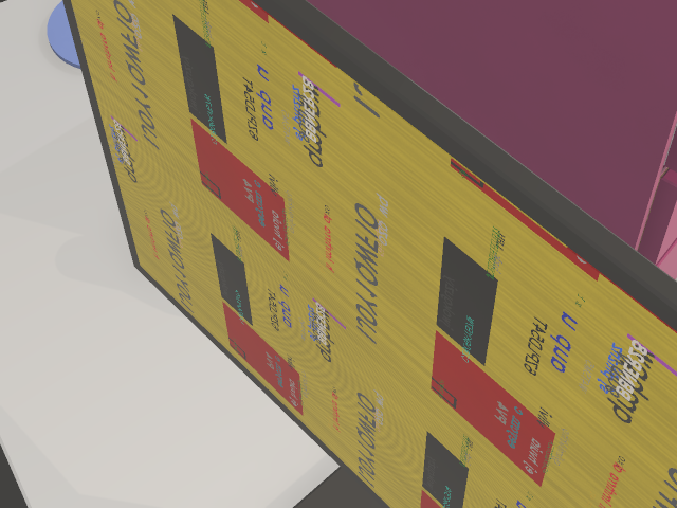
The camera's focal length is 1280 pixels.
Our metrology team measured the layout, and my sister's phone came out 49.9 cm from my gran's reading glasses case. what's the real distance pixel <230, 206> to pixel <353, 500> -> 24.7 cm.
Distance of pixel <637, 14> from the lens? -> 59.4 cm.
